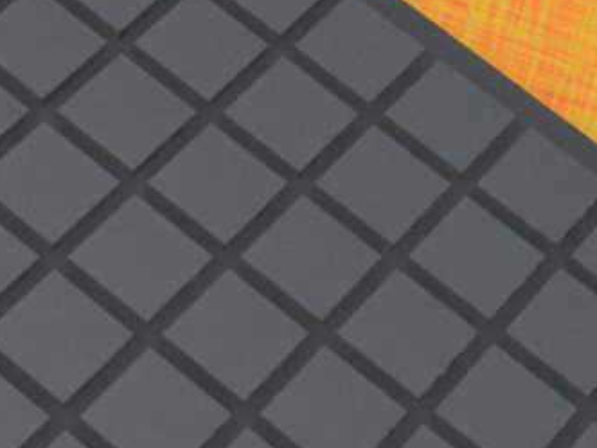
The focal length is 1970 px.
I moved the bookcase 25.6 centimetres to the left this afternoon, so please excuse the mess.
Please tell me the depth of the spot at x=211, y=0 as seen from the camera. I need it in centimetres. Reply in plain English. The spot at x=211, y=0 sits 33.3 centimetres from the camera.
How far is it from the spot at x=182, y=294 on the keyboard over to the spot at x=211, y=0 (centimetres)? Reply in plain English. As the crow flies, the spot at x=182, y=294 on the keyboard to the spot at x=211, y=0 is 5.7 centimetres.
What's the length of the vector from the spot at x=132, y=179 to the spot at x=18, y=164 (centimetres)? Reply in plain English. Between the spot at x=132, y=179 and the spot at x=18, y=164, the distance is 1.8 centimetres.
